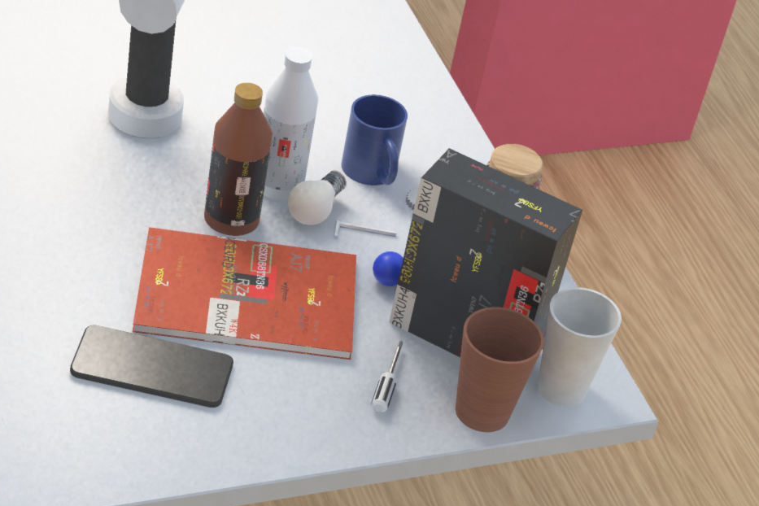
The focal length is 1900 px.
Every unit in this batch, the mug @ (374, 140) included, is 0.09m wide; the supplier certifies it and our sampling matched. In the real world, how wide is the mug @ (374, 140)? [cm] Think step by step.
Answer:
True size = 9.0 cm (given)
There's nothing to calculate: the width is 9.0 cm.
